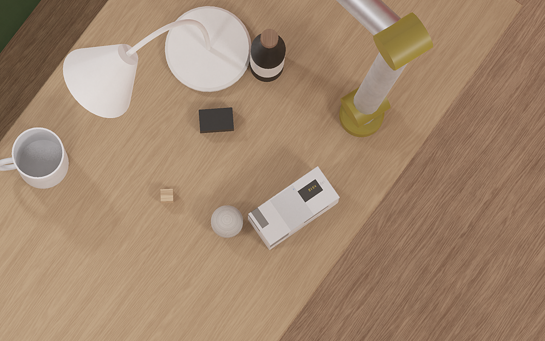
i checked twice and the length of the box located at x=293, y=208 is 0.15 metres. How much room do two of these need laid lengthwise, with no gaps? 0.3 metres
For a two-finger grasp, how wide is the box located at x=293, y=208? ~0.07 metres
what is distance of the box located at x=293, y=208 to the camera ~3.7 metres
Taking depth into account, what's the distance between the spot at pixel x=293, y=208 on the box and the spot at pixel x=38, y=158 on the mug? ~0.46 metres
